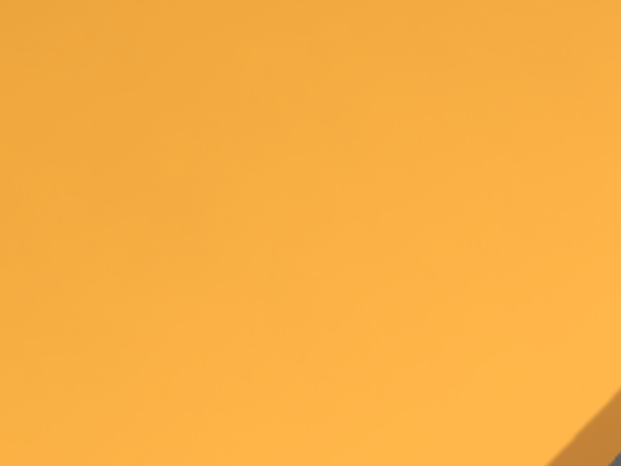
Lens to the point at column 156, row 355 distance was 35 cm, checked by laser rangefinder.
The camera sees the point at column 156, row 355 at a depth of 35 cm.
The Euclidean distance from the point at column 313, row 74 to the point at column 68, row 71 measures 6.8 cm.
